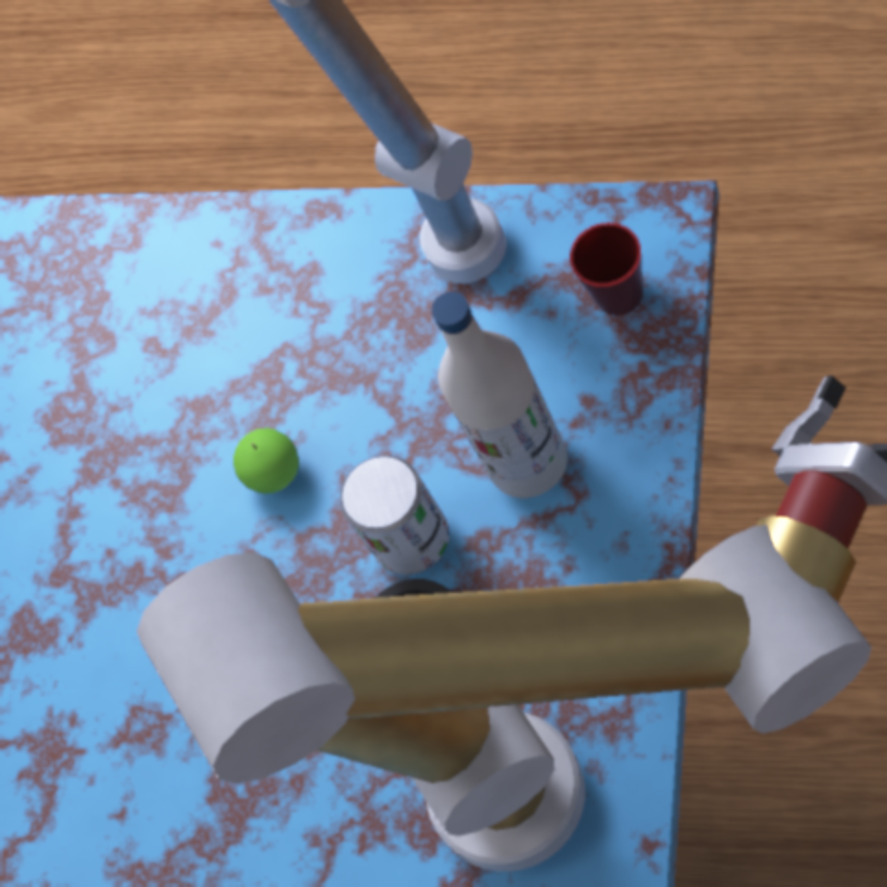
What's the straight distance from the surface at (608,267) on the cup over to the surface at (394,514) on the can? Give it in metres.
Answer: It comes to 0.34 meters.
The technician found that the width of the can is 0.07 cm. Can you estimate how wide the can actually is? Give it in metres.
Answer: 0.07 cm can't be right. It looks like about 0.07 meters.
